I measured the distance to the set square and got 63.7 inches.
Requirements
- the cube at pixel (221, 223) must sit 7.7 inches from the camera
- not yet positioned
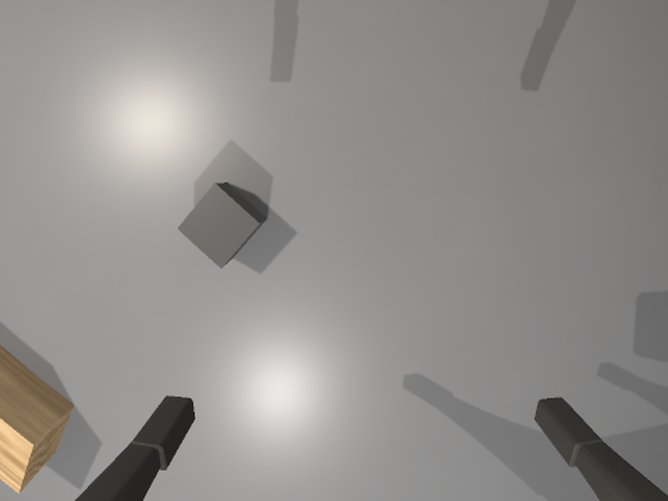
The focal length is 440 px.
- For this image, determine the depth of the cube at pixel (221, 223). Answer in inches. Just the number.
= 9.3
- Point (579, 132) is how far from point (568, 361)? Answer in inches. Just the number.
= 6.6
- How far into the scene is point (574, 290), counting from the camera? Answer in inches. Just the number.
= 11.2
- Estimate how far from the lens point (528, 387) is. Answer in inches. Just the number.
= 11.6
